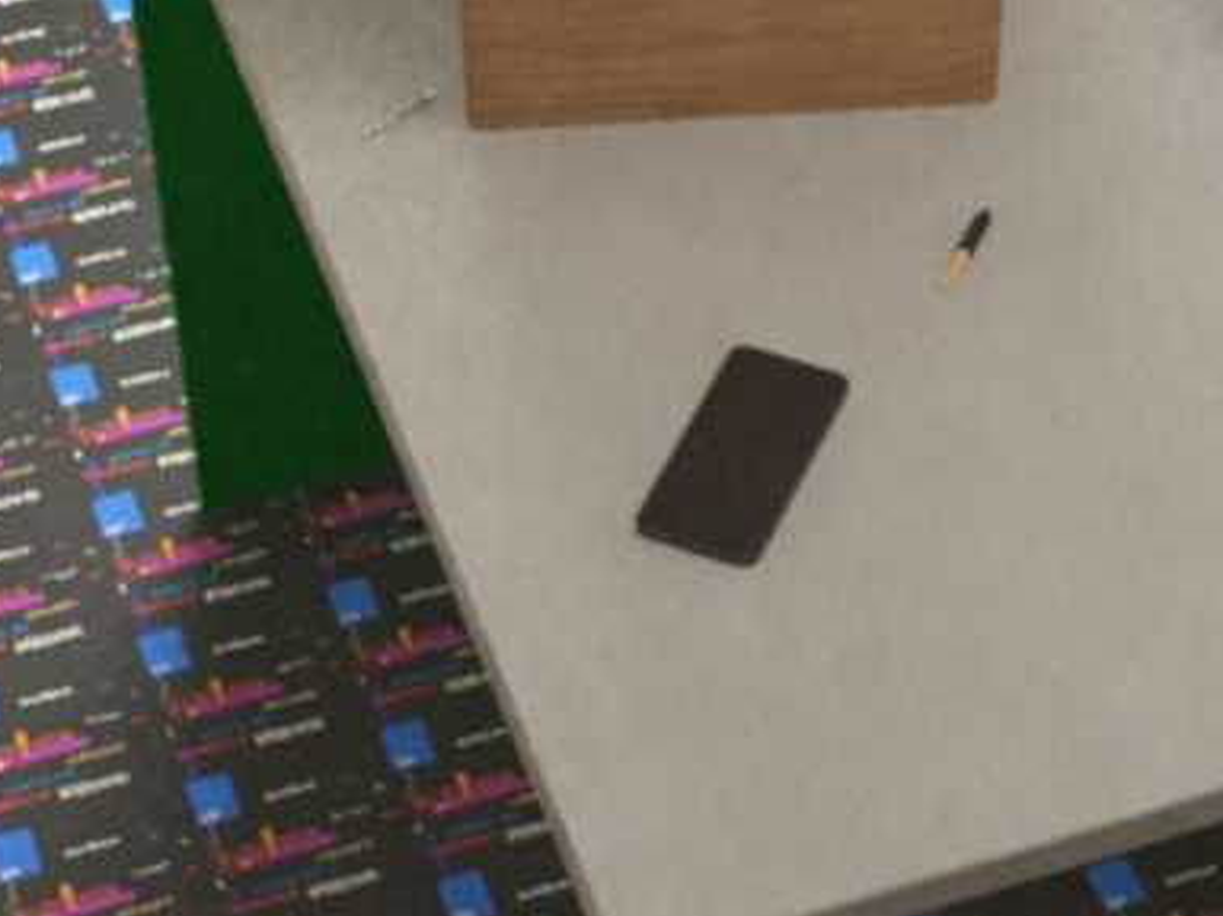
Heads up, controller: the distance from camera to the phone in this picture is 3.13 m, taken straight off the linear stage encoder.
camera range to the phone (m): 3.13
